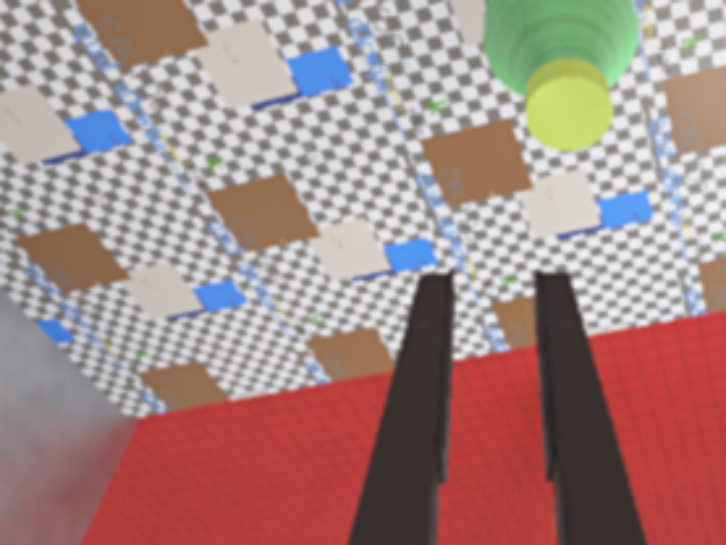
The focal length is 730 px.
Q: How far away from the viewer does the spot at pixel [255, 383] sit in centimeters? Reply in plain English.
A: The camera is 69.7 cm from the spot at pixel [255, 383].
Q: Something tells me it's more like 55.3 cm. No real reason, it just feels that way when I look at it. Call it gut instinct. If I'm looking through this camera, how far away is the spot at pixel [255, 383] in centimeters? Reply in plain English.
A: 69.7 cm from the camera.
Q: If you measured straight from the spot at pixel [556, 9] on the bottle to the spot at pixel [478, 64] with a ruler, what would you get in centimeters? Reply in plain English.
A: Roughly 19 cm in a straight line.
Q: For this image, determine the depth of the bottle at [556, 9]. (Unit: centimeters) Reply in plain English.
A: 24.8 cm or so.
